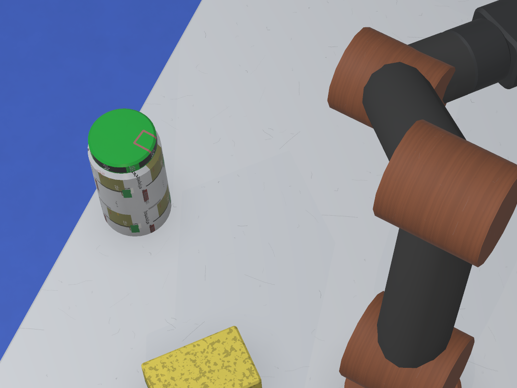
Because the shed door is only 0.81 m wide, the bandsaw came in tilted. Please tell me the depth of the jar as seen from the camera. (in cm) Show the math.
True span ≈ 6.4 cm
Edge pixels: (94, 181), (164, 163)
Span in pixels = √((164 - 94)² + (181 - 163)²) = 72 px
Focal length ≈ 1630 px
Depth = focal length · true span / span in pixels = 1630 · 6.4 / 72 = 144.9 cm
